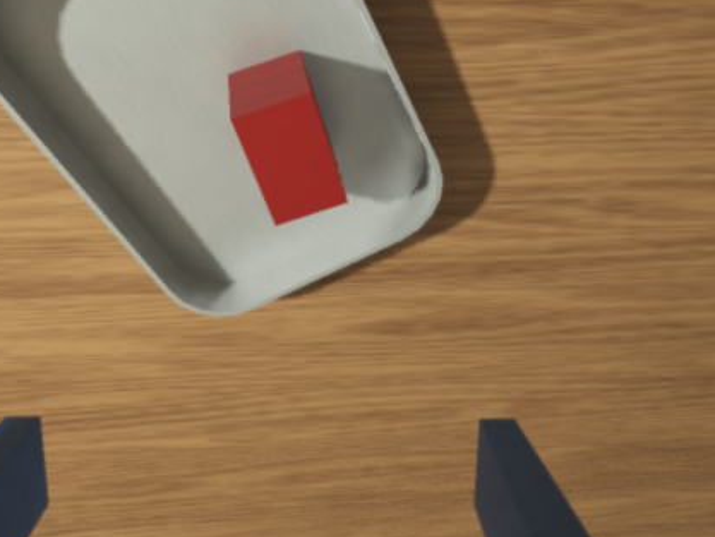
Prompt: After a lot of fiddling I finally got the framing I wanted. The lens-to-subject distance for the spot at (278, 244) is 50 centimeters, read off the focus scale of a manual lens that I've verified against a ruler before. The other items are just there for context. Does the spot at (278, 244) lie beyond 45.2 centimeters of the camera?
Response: yep

